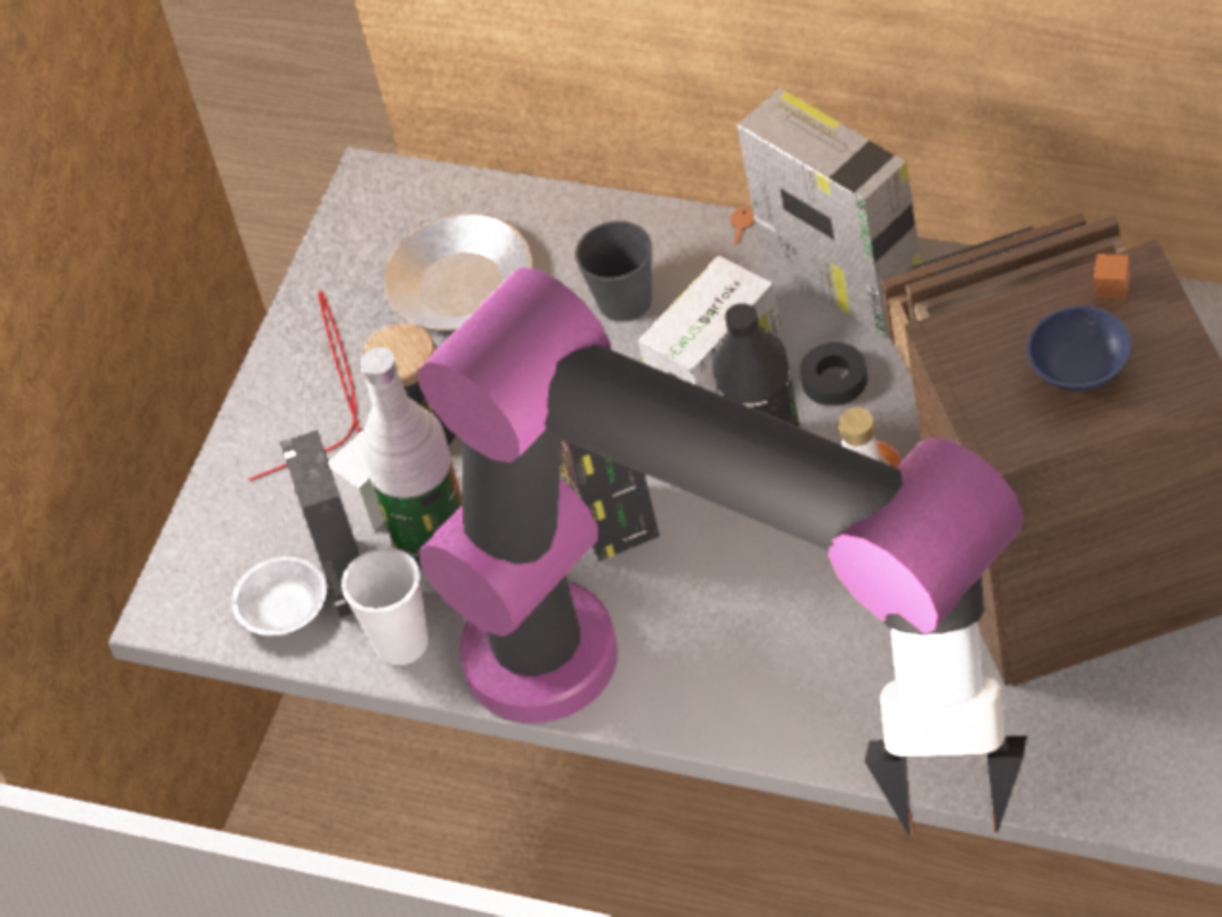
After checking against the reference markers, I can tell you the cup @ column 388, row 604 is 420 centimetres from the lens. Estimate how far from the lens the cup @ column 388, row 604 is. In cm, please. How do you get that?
Depth = 420.0 cm (from the question)
There's nothing to calculate: the depth is 420.0 cm.
